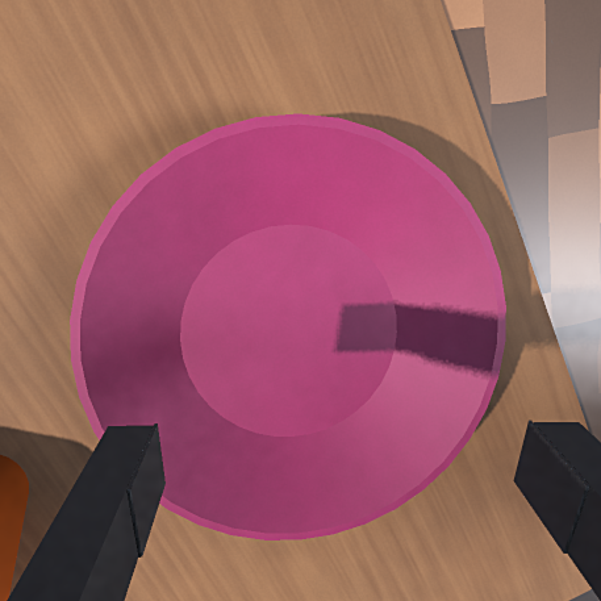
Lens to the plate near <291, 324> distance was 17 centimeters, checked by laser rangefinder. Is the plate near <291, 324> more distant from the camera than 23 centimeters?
no
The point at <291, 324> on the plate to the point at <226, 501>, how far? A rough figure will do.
7 centimeters
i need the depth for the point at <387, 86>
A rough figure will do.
17 centimeters
